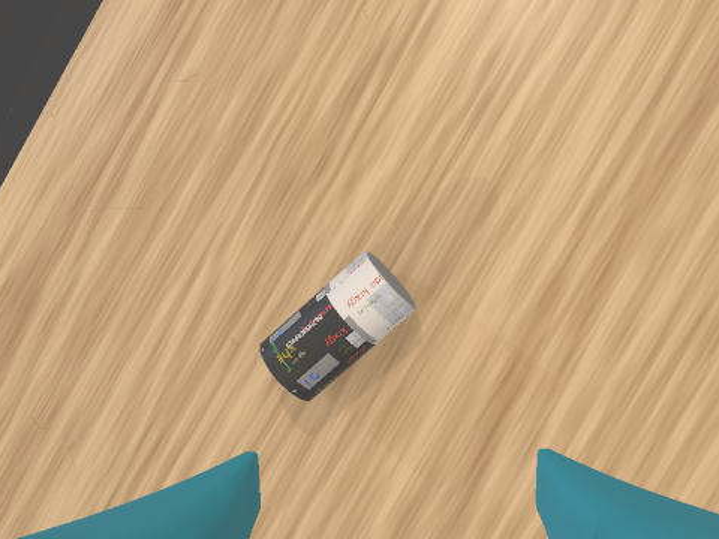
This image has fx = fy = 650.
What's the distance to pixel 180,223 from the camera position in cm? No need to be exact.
~32 cm
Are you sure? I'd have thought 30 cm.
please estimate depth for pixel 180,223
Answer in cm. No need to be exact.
~32 cm
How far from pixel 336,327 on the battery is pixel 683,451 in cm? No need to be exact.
~15 cm
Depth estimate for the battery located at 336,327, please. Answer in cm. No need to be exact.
~26 cm
